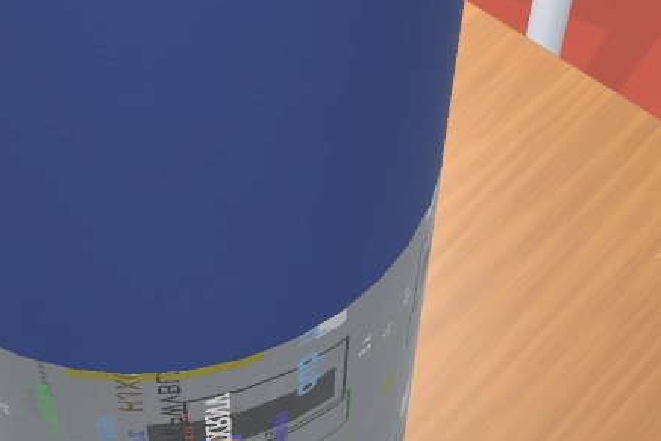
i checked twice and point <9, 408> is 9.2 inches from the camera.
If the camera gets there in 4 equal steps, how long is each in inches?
2.3 inches
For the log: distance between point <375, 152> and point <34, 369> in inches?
About 2.3 inches
